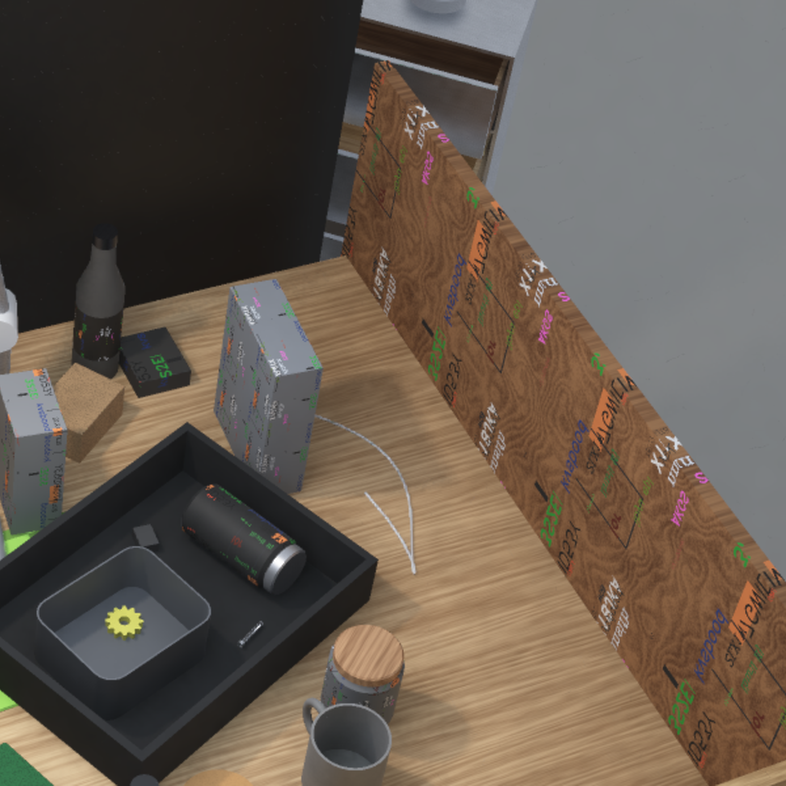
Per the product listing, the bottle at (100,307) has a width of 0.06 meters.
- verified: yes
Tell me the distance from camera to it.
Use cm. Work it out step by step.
Real size = 6.0 cm (your figure)
Edge pixels: (76, 298), (123, 302)
Apparent size = sqrt((123 - 76)^2 + (302 - 298)^2) = 47 px
Focal length: about 2310 px
Distance = focal length * real size / apparent size = 2310 * 6.0 / 47 = 294.9 cm
